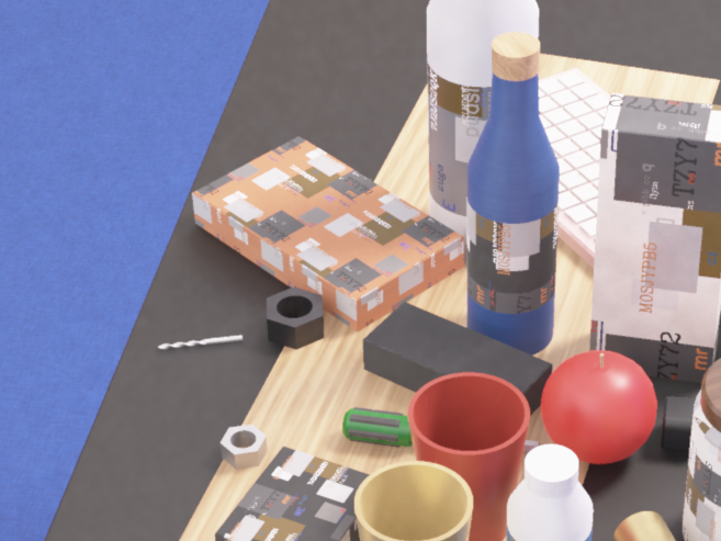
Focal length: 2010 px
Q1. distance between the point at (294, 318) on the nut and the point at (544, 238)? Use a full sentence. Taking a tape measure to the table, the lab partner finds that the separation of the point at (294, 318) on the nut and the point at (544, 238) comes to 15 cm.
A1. In the real scene, the point at (294, 318) on the nut and the point at (544, 238) are separated by 15 cm, point to point.

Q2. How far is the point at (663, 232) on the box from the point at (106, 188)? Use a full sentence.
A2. A straight line from the point at (663, 232) on the box to the point at (106, 188) would be 140 cm long.

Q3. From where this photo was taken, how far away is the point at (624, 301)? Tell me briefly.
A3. The point at (624, 301) sits 106 cm from the camera.

